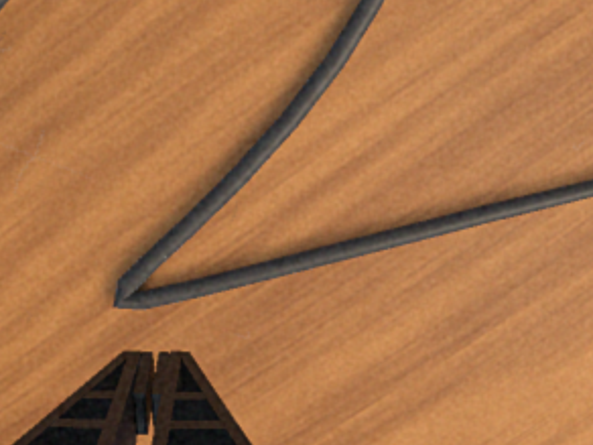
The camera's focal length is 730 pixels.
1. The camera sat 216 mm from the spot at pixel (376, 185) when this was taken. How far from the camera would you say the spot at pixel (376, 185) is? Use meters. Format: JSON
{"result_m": 0.216}
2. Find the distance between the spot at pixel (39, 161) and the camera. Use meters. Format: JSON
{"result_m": 0.195}
